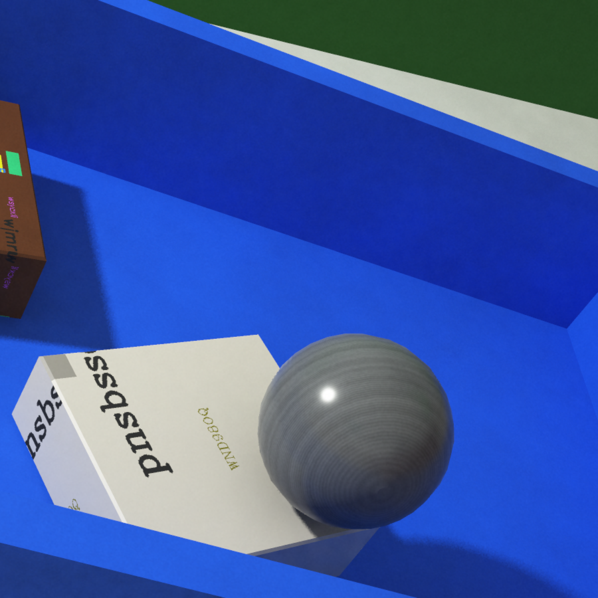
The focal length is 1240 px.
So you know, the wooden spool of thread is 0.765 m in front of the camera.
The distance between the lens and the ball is 0.333 m.
